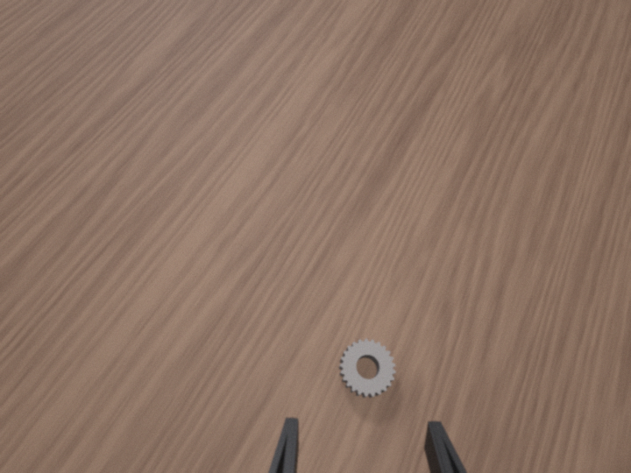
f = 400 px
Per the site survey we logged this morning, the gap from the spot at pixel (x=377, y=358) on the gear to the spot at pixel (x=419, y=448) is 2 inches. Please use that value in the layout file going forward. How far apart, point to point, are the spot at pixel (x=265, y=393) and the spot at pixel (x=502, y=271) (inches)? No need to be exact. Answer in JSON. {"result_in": 7}
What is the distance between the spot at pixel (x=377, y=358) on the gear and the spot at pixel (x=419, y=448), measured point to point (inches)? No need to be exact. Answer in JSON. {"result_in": 2}
